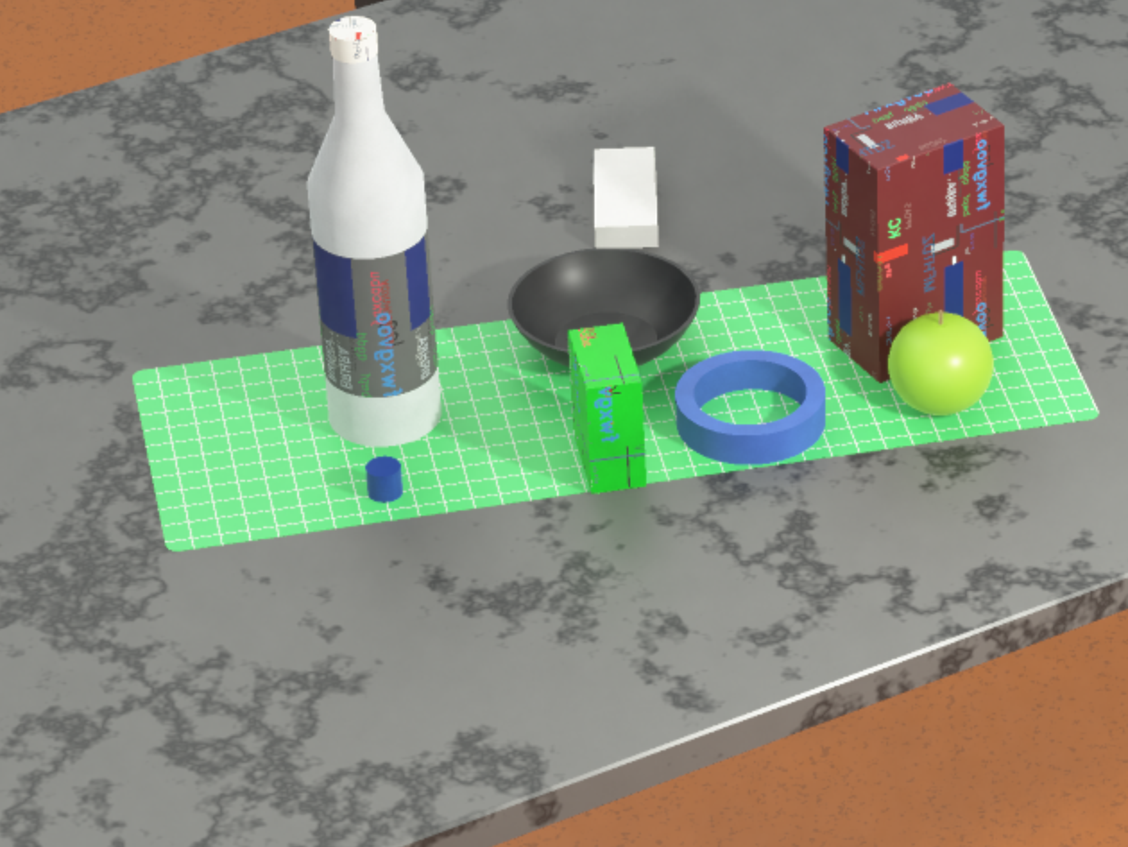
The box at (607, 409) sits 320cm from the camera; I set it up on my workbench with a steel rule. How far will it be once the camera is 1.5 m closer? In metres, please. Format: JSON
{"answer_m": 1.7}
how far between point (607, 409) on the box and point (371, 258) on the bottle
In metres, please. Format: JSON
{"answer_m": 0.18}
